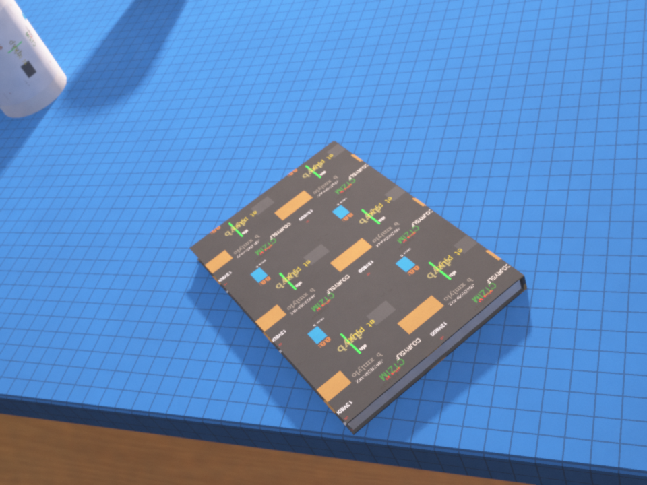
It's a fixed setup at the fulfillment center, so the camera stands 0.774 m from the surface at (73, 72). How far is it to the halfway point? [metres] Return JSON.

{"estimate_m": 0.387}

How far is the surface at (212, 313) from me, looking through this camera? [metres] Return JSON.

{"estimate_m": 0.51}

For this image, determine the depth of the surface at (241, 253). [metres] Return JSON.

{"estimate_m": 0.518}

